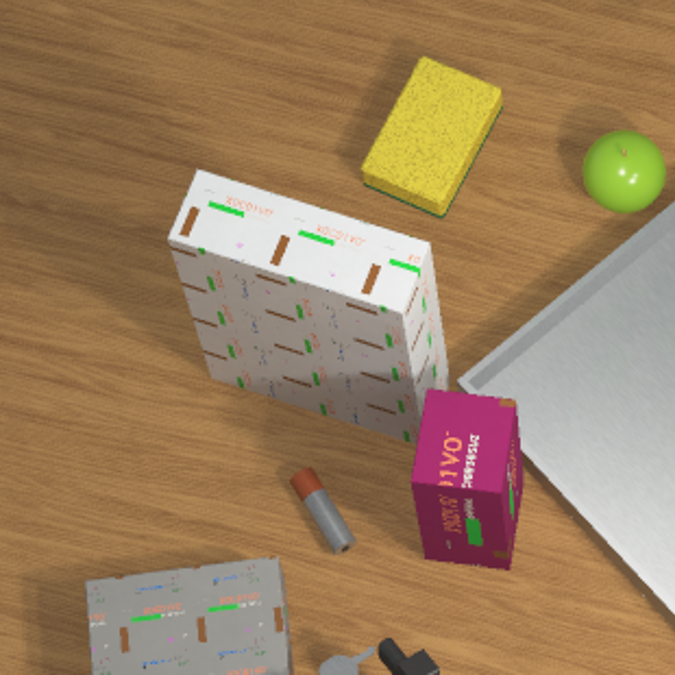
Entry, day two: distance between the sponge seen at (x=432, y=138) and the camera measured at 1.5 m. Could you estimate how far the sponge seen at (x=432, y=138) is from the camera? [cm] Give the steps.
Distance from the camera = 150.0 cm (given)
There's nothing to calculate: the depth is 150.0 cm.
